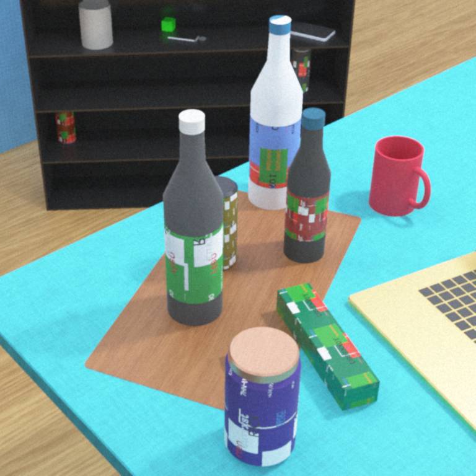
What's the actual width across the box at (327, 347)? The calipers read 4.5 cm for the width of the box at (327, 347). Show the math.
Physical size = 4.5 cm (given)
Answer: 4.5 cm
